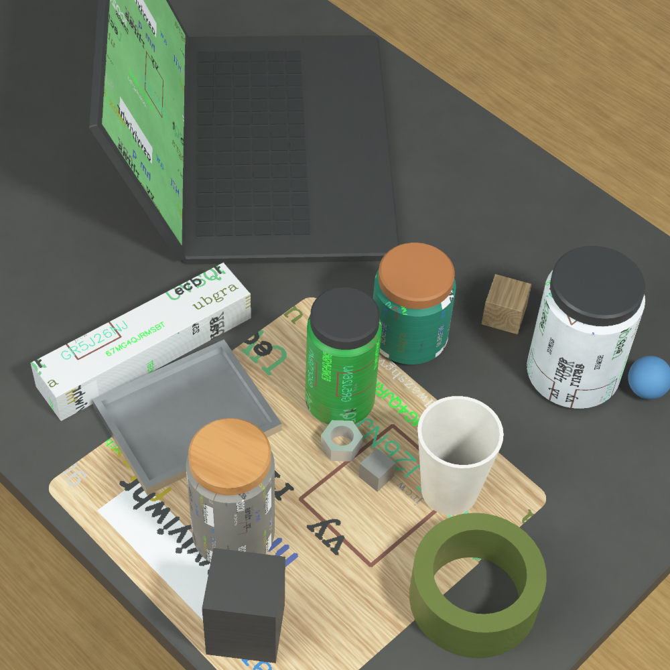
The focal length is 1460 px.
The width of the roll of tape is 105 millimetres.
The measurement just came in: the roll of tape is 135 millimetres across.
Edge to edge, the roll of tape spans 135 millimetres.
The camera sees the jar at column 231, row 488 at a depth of 1441 millimetres.
